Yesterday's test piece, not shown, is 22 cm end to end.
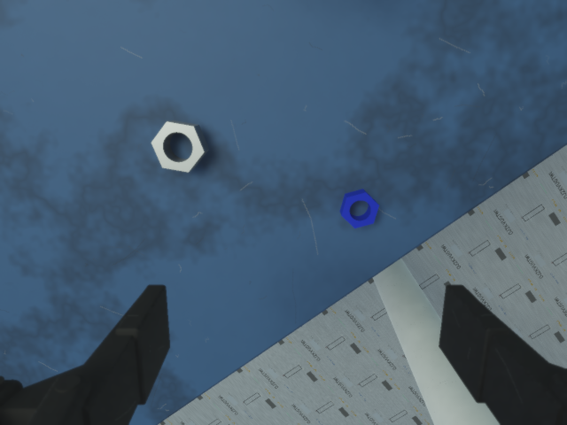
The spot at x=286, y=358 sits 135 cm from the camera.
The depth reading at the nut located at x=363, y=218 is 24 cm.
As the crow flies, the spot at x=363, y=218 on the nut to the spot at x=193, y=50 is 13 cm.
